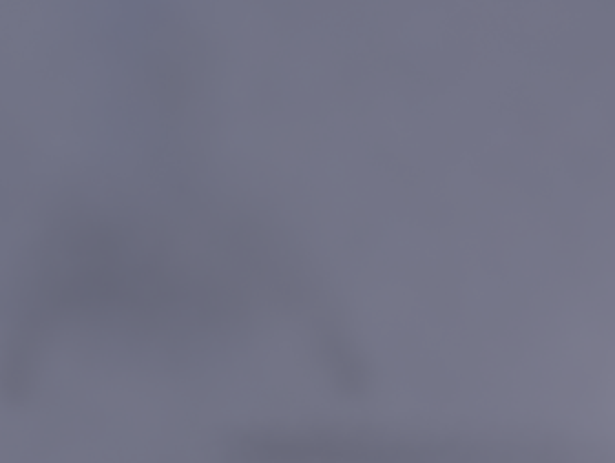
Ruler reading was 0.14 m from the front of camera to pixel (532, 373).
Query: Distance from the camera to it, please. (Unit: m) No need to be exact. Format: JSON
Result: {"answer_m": 0.14}
